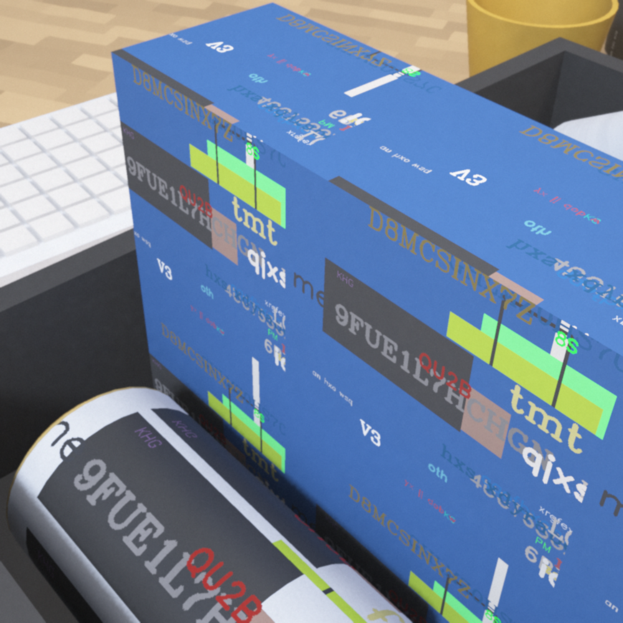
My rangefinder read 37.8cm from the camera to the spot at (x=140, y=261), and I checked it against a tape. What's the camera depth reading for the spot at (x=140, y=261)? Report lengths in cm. 37.8 cm
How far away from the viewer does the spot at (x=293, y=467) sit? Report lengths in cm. ~35.1 cm
